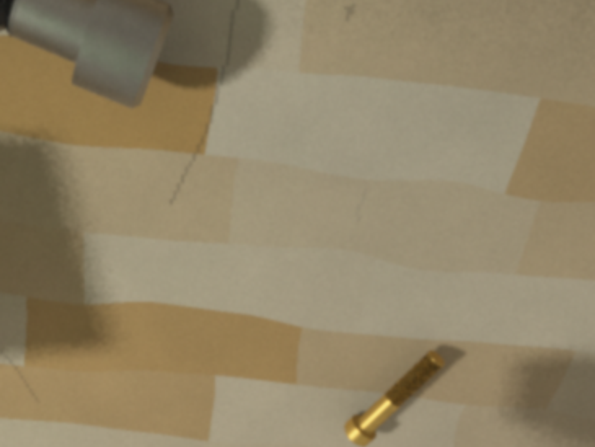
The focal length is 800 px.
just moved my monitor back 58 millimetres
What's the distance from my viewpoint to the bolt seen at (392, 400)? Maybe 153 millimetres.
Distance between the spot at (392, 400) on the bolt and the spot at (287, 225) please I'd say 42 millimetres.
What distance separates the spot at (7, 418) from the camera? It's roughly 157 millimetres from the lens.
